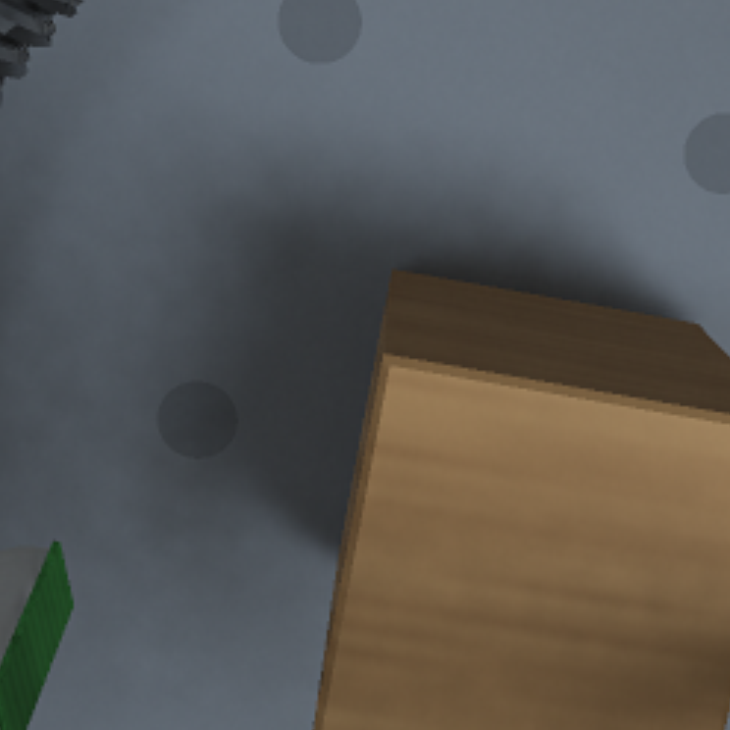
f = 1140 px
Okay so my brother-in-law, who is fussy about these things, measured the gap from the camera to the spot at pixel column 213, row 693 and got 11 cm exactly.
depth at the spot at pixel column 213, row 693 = 11 cm
